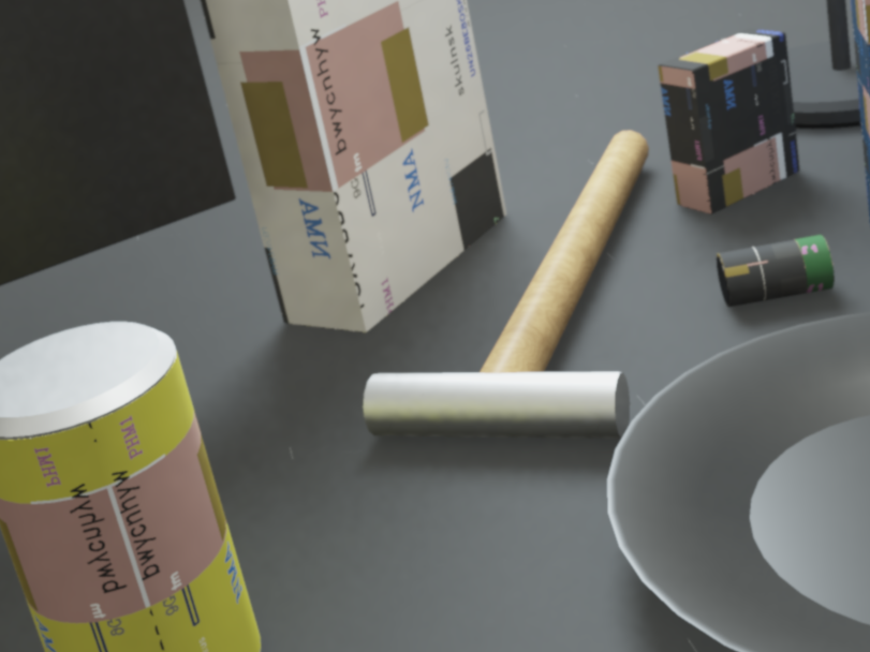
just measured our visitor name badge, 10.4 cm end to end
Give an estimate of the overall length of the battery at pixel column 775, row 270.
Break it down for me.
Depth ≈ 59.7 cm
Opposite edges: (719, 281), (831, 260)
Span in pixels = √((831 − 719)² + (281 − 260)²) = 114 px
Focal length ≈ 1280 px
True span = depth × span in pixels ÷ focal length = 59.7 × 114 ÷ 1280 = 5.3 cm
